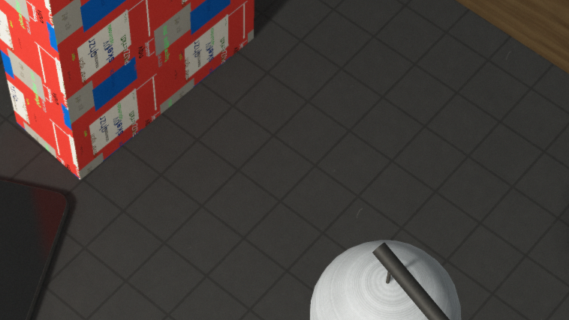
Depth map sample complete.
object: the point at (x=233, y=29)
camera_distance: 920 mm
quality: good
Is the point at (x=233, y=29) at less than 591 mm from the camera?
no
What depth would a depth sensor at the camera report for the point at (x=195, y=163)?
901 mm from the camera.
